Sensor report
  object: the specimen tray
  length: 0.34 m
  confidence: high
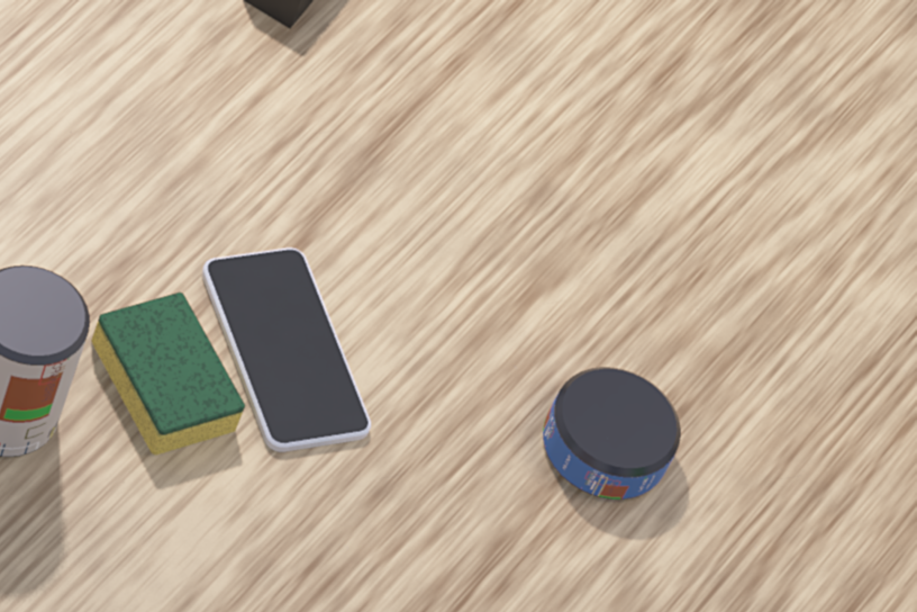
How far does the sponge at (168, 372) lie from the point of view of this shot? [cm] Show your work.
Real span ≈ 10.0 cm
Edge pixels: (131, 305), (204, 440)
Span in pixels = √((204 − 131)² + (440 − 305)²) = 153 px
Focal length ≈ 4190 px
Distance = focal length × real span / span in pixels = 4190 × 10.0 / 153 = 273.9 cm
